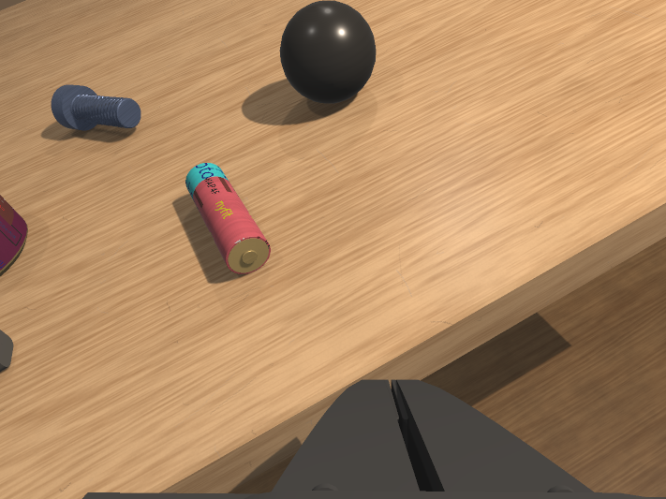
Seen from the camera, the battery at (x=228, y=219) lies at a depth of 22.6cm.
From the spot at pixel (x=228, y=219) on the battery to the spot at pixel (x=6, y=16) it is 61.7cm.
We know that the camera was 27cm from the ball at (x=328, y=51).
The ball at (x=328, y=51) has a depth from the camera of 27cm.
